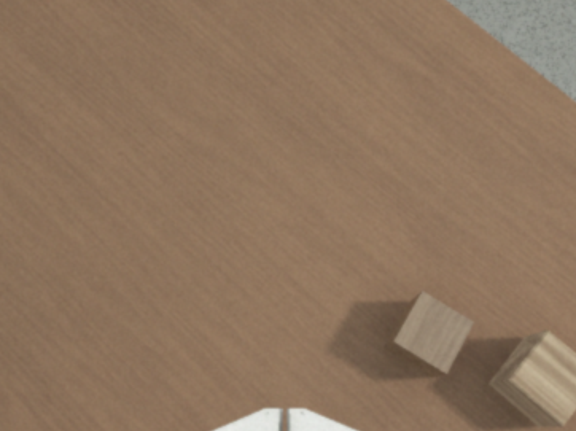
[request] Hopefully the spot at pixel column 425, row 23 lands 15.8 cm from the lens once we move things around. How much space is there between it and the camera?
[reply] around 47.6 cm
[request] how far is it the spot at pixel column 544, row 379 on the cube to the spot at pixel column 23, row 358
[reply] around 29.2 cm
